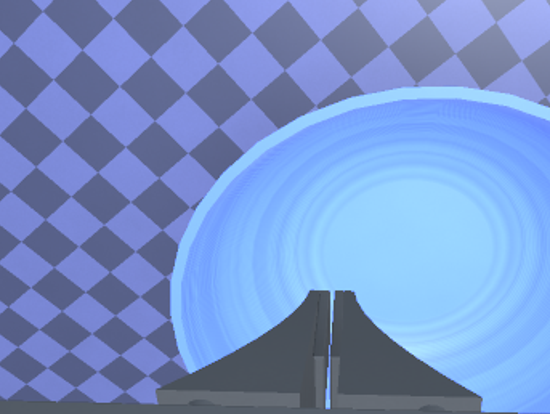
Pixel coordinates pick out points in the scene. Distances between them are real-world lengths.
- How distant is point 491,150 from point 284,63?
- 71 millimeters
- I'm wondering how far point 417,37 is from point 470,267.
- 86 millimeters
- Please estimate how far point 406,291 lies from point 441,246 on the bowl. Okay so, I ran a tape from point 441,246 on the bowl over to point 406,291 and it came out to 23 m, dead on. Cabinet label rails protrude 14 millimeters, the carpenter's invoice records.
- I think there's been a mix-up: it looks like 23 millimeters, not 23 m.
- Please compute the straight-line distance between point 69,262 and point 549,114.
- 179 millimeters
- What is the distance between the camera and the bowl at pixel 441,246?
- 213 millimeters
